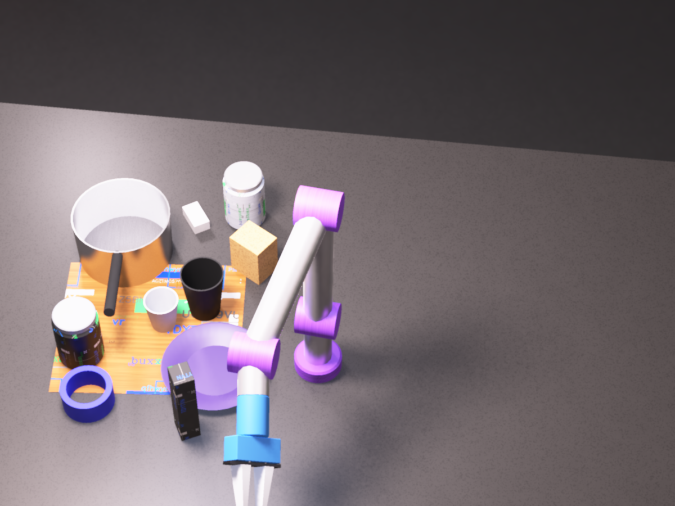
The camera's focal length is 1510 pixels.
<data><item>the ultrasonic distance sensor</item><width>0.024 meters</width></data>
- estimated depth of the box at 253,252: 3.03 meters.
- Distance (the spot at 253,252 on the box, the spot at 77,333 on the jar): 0.39 meters.
